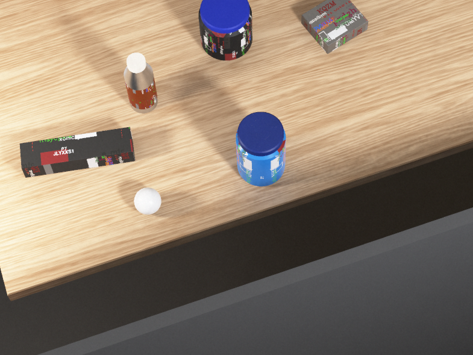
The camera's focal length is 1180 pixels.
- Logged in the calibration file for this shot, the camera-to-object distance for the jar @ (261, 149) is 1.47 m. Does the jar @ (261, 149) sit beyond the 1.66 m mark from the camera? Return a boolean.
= false
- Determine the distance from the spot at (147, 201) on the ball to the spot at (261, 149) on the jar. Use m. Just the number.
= 0.17
